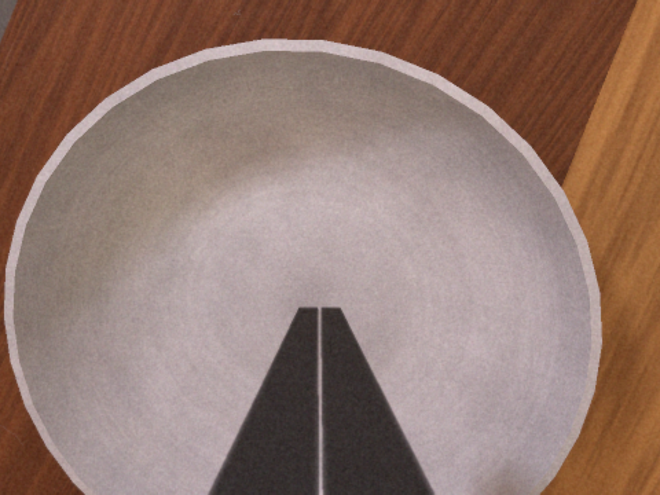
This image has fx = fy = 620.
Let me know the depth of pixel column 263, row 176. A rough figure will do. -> 0.22 metres
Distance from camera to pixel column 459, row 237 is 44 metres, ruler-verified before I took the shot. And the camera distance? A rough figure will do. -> I think there's been a mix-up: it looks like 0.21 metres, not 44 metres.
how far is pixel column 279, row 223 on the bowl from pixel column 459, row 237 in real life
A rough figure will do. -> 0.06 metres
